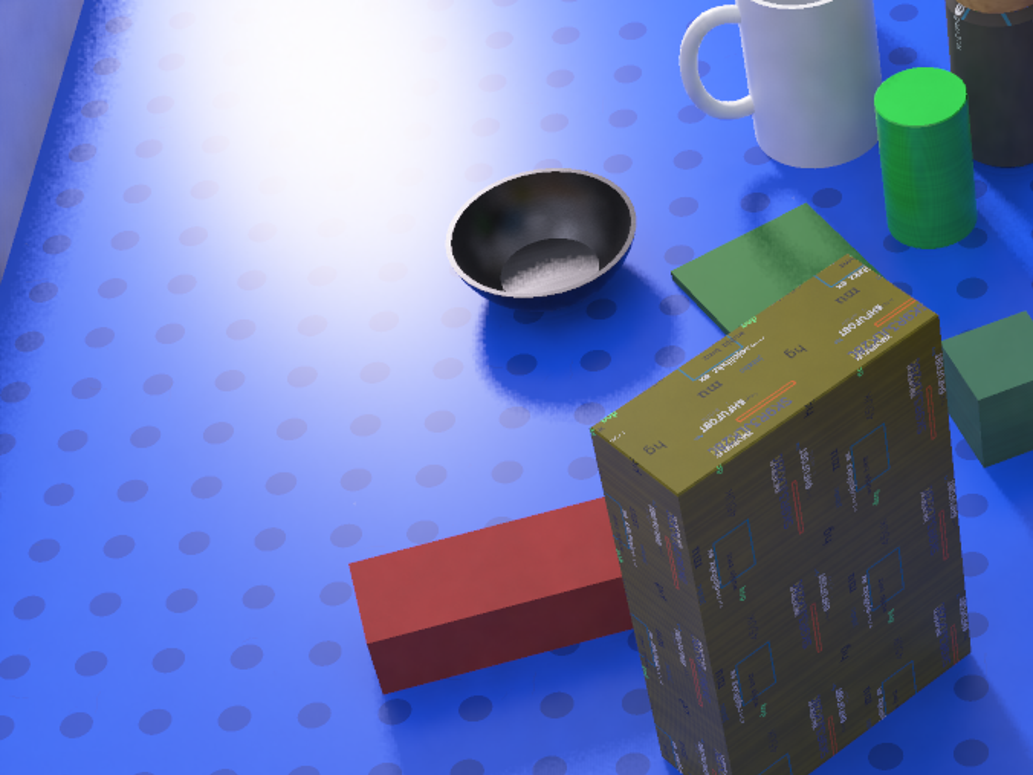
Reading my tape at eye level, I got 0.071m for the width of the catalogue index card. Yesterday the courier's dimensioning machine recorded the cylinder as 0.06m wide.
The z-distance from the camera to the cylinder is 2.05m.
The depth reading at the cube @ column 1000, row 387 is 1.93m.
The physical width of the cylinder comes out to 0.06m.
